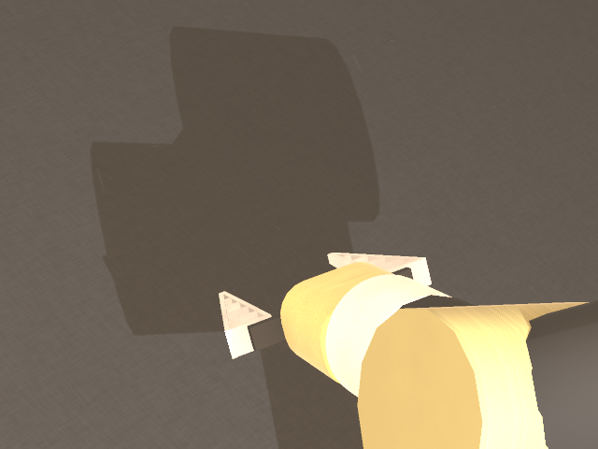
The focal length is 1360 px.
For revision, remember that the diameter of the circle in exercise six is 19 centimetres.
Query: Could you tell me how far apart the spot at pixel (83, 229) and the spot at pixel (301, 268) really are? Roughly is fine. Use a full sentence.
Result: Between the spot at pixel (83, 229) and the spot at pixel (301, 268), the distance is 17 centimetres.
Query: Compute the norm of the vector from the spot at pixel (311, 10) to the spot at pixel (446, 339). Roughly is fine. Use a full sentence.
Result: Measured point to point, the spot at pixel (311, 10) and the spot at pixel (446, 339) are 80 centimetres apart.
